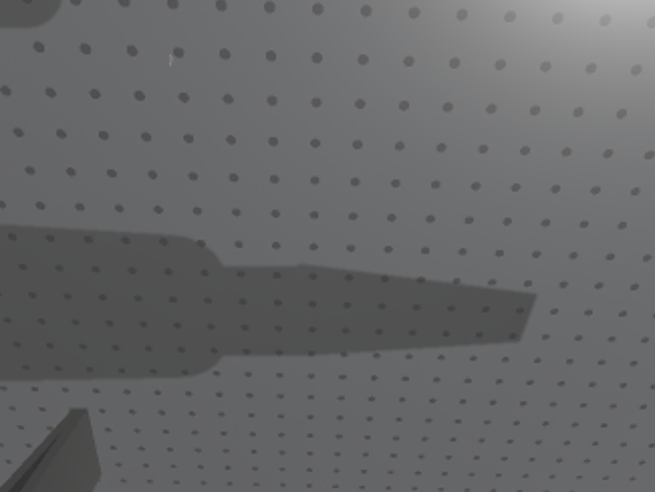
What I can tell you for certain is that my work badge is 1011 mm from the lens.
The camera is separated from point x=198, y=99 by 100 mm.
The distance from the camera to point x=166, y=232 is 118 mm.
